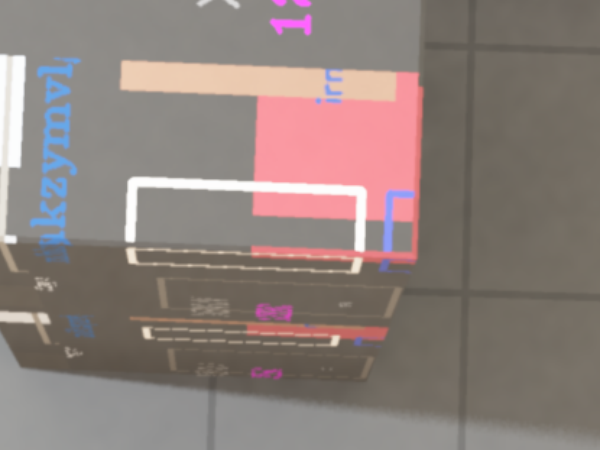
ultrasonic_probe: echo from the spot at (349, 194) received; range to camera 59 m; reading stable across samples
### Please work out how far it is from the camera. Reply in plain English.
Roughly 58.9 cm. The 59 m figure must have the wrong number or unit.

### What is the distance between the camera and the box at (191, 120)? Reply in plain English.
Roughly 59 cm from the viewpoint.

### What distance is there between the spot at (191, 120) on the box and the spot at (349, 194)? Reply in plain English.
It's about 2.6 cm.

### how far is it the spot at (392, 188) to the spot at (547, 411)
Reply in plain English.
Estimated: 21.7 cm.

